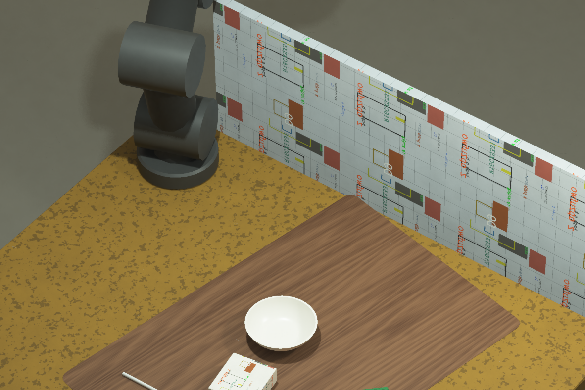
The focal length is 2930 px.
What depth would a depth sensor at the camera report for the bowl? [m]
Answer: 4.69 meters
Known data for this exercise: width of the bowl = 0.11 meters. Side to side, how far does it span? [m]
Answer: 0.11 meters
